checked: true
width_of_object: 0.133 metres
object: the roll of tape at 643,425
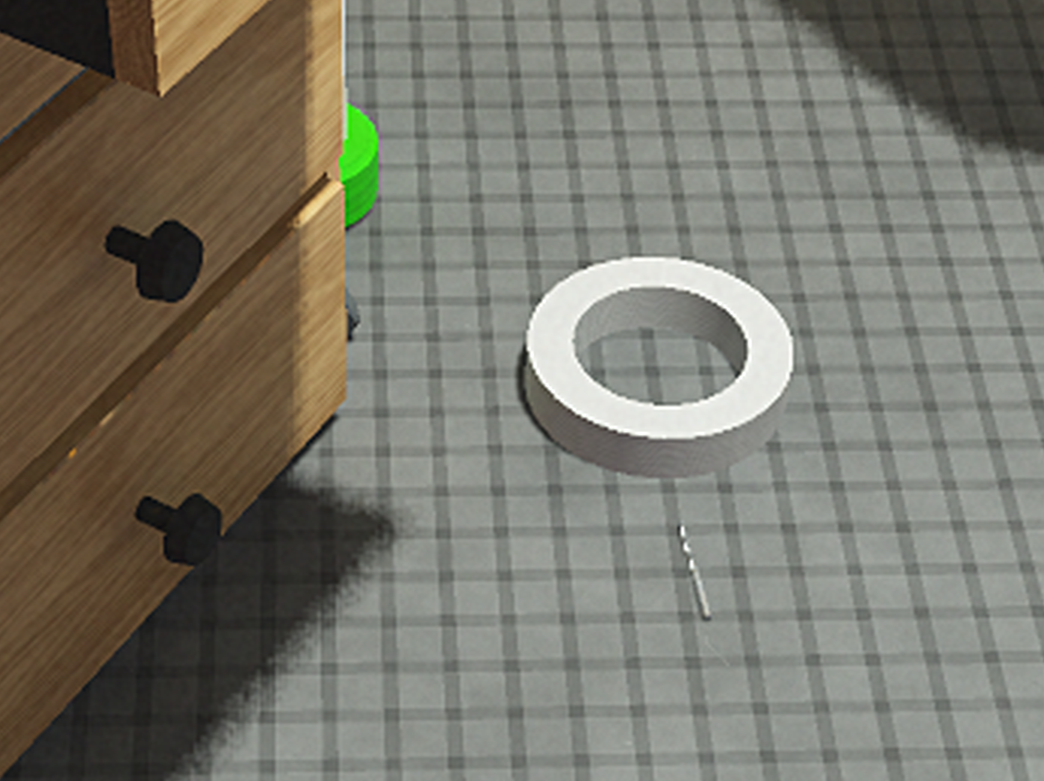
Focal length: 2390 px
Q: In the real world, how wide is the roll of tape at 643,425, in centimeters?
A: 13.3 centimeters
